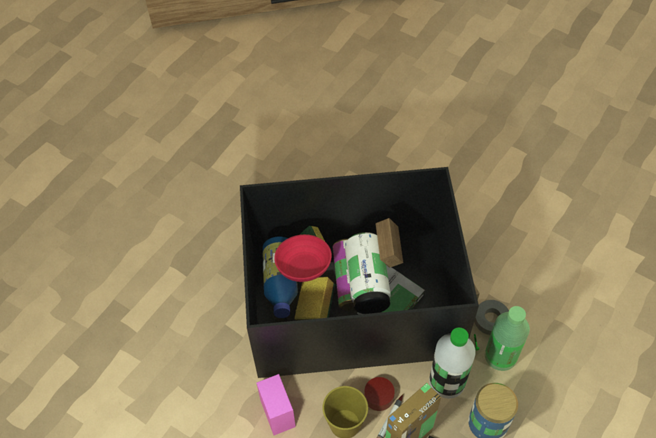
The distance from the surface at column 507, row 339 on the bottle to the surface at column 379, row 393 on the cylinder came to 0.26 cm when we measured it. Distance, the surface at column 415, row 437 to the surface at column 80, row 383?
0.65 m.

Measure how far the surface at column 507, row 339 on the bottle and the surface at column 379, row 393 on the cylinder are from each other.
About 0.26 m, going by the photo. Is 0.26 cm a typo?

